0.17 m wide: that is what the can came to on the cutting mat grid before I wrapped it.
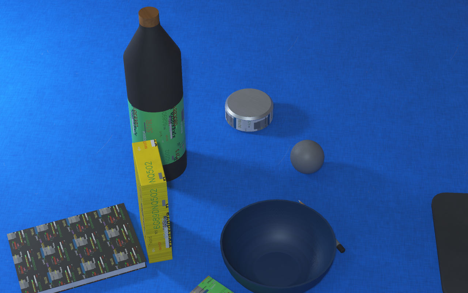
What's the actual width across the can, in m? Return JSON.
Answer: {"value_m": 0.17}
